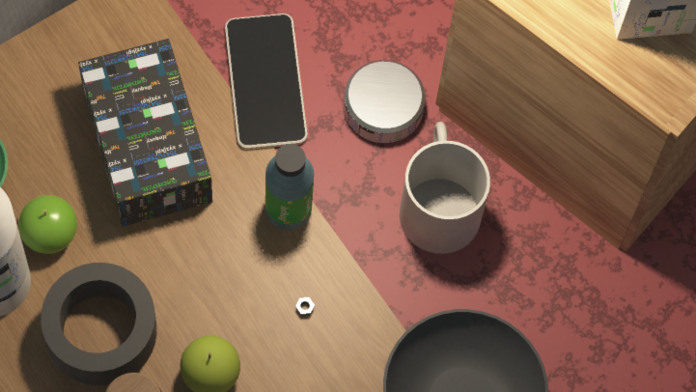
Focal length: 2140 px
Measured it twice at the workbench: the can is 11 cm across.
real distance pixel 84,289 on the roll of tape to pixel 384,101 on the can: 49 cm
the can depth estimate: 293 cm
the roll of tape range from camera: 282 cm
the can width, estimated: 11 cm
